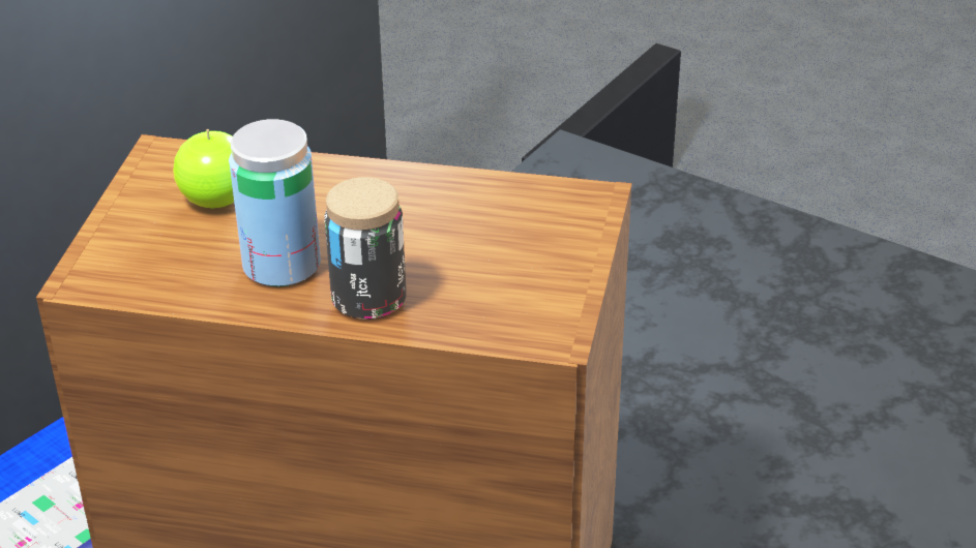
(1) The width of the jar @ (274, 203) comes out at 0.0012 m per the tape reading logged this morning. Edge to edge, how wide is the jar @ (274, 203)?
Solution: It looks closer to 0.07 m, so I'd double-check that 0.0012 m.
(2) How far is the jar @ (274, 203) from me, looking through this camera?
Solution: Approximately 1.51 m.
